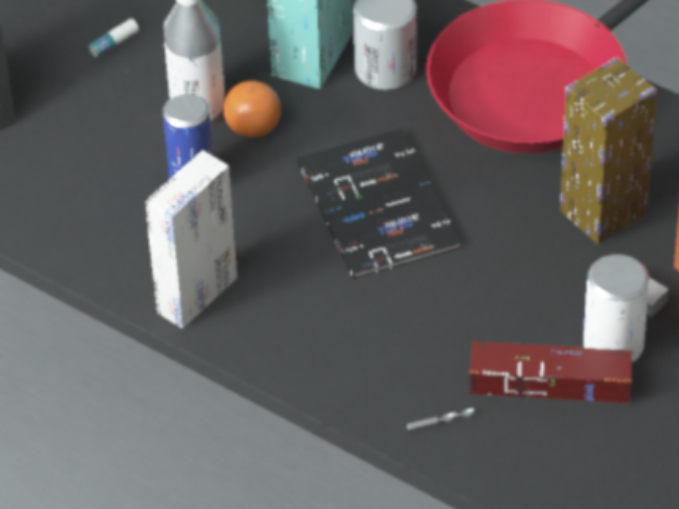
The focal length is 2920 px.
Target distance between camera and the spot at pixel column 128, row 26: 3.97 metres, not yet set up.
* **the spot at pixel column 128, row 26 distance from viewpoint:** 3.61 metres
